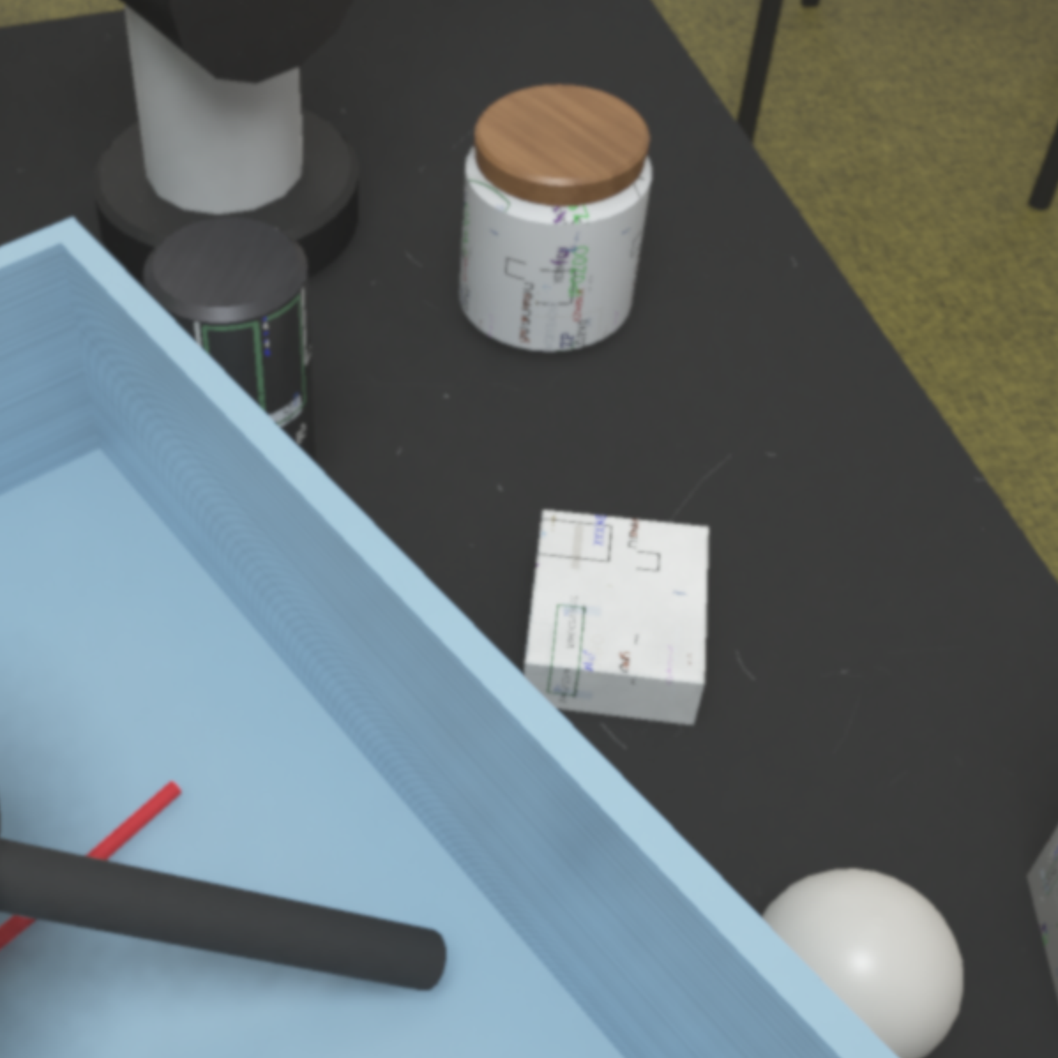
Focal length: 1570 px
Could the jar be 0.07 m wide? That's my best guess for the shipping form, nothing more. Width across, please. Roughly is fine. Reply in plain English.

Roughly 0.08 m.

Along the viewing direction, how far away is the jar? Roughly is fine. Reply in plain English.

Around 0.71 m.

